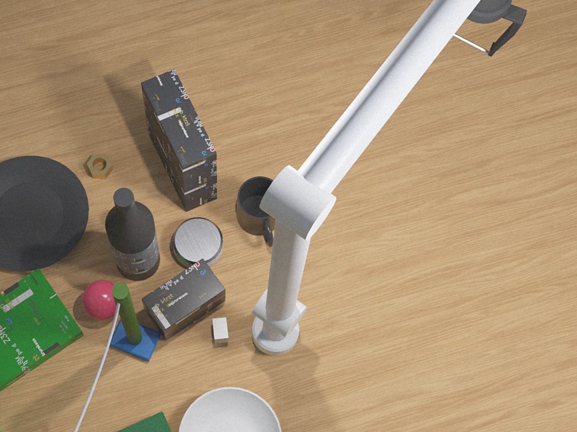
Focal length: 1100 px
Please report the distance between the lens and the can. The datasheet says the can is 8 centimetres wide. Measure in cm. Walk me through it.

Actual size = 8.0 cm, as given
Opposite edges: (172, 243), (222, 241)
Size in pixels = √((222 - 172)² + (243 - 241)²) = 50 px
Depth = focal length · actual size / size in pixels = 1100 · 8.0 / 50 = 176.0 cm
